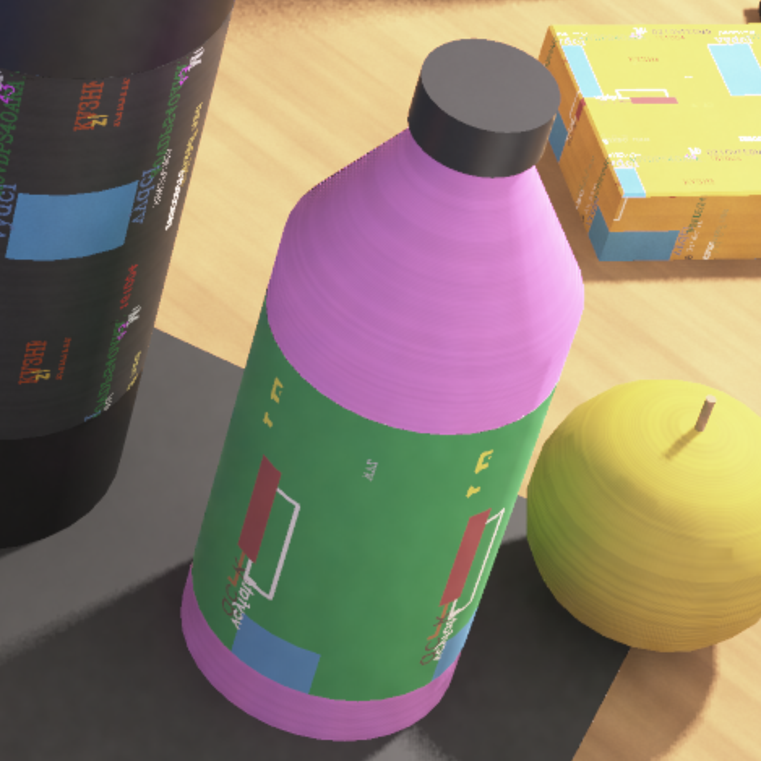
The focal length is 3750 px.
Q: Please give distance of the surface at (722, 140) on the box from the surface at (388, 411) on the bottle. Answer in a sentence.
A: A string stretched from the surface at (722, 140) on the box to the surface at (388, 411) on the bottle would measure 25.6 cm.
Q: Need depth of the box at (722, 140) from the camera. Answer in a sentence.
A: The depth at the box at (722, 140) is 103.1 cm.
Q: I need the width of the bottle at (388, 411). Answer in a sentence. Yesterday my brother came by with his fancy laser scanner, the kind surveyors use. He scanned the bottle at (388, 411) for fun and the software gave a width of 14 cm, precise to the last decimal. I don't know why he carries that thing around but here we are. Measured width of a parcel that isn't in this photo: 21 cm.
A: The width of the bottle at (388, 411) is 14 cm.
